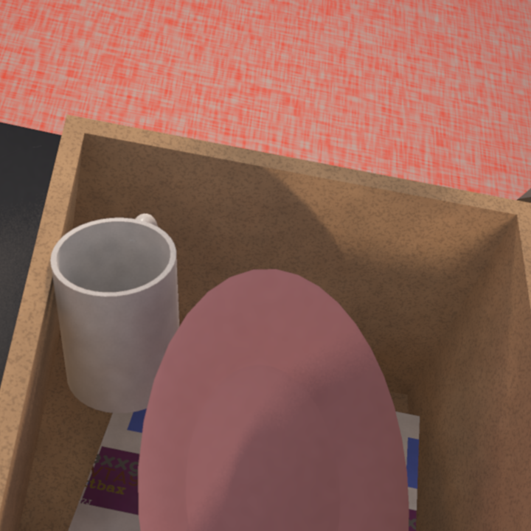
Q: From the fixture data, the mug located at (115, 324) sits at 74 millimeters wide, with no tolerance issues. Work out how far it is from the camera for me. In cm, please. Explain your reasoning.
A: Real size ≈ 7.4 cm (given)
Edge pixels: (59, 323), (178, 307)
Apparent size = √((178 − 59)² + (323 − 307)²) = 120 px
Focal length ≈ 1060 px
Distance = focal length × real size / apparent size = 1060 × 7.4 / 120 = 65.4 cm
